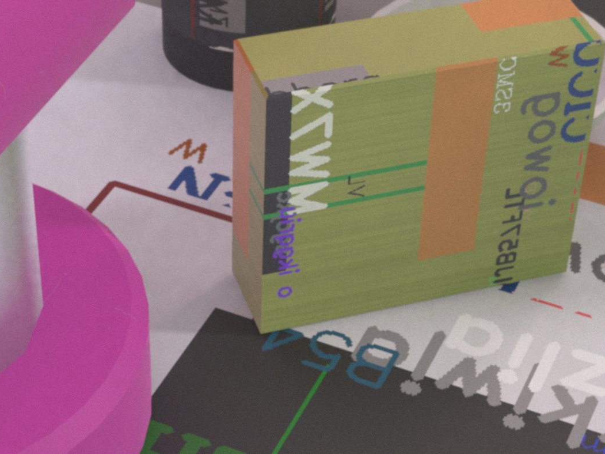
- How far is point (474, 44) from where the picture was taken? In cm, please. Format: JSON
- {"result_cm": 41.2}
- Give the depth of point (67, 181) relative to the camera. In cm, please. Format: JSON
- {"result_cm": 48.9}
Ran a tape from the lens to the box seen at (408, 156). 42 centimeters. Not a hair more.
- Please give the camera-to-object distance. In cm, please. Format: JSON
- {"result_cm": 42}
